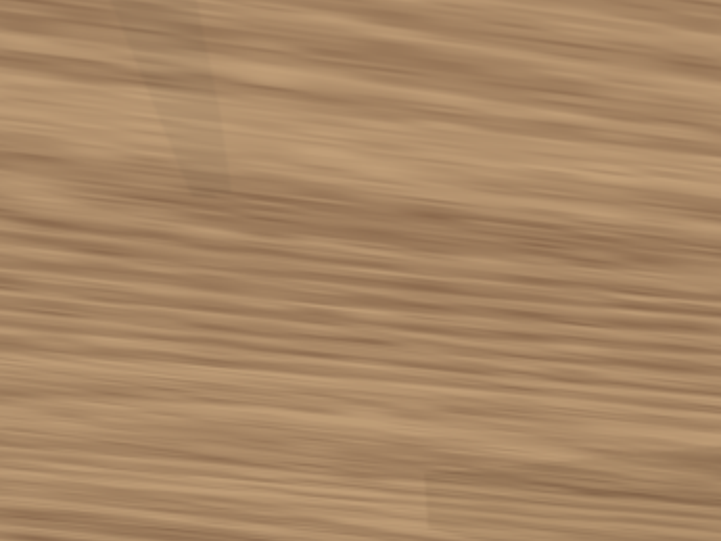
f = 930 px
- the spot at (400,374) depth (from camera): 140 mm
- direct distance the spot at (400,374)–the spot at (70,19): 64 mm
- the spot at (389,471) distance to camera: 147 mm
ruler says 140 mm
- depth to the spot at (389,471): 140 mm
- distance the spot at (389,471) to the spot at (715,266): 57 mm
